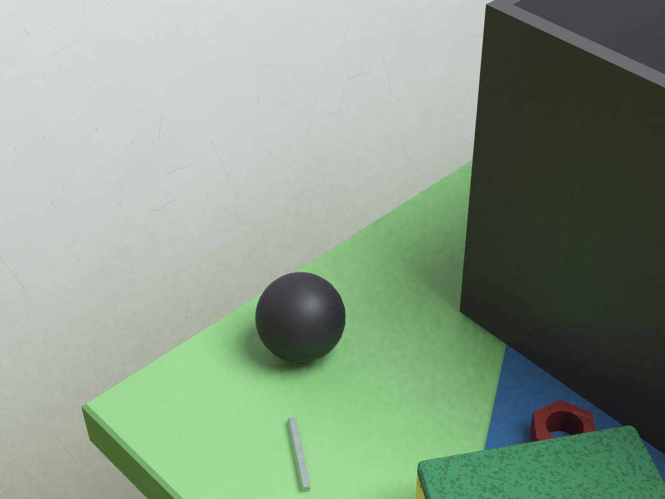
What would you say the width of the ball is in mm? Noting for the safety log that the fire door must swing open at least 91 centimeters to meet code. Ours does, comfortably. 42
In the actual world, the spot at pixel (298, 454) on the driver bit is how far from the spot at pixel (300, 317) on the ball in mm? 62
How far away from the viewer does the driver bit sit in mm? 468
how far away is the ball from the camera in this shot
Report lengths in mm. 486
